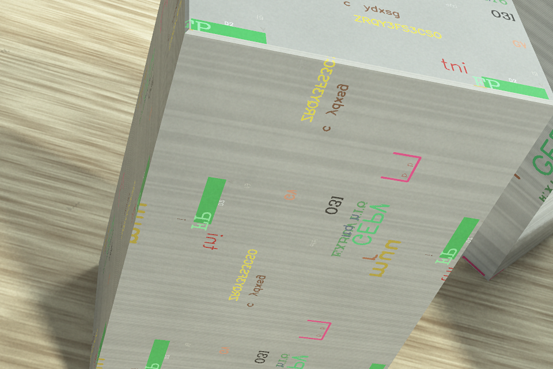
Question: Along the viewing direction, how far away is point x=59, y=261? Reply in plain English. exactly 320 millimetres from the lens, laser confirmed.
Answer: Along the camera's viewing axis, point x=59, y=261 is 320 millimetres out.

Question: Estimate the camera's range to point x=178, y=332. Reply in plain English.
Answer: The z-distance from the camera to point x=178, y=332 is 258 millimetres.

